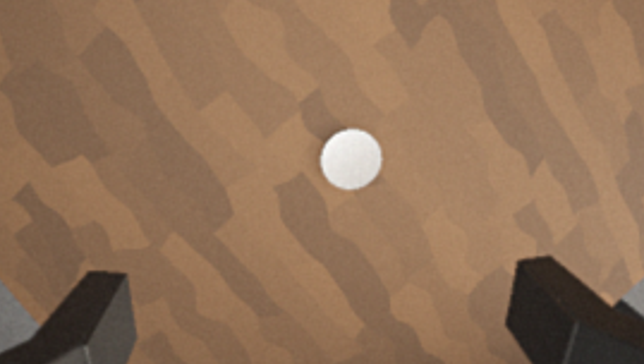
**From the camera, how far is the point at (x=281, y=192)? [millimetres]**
216

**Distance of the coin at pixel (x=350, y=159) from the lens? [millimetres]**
213

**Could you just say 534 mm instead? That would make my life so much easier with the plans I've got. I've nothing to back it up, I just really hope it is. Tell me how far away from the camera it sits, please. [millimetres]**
213

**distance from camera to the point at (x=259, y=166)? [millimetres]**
211

